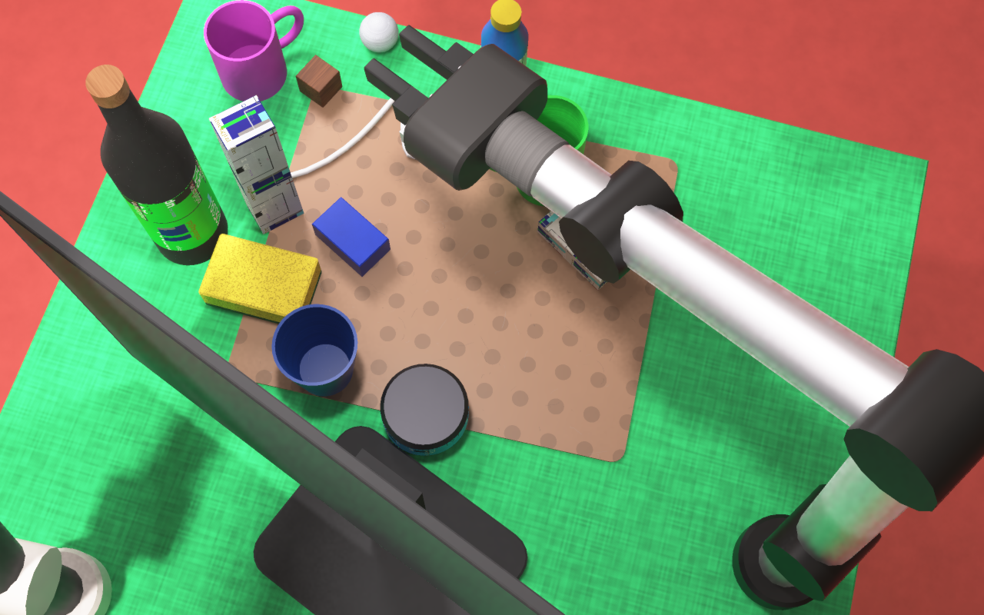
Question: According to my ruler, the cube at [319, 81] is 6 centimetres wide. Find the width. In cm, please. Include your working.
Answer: Physical span ≈ 6.0 cm (your figure)
So the width is 6.0 cm.
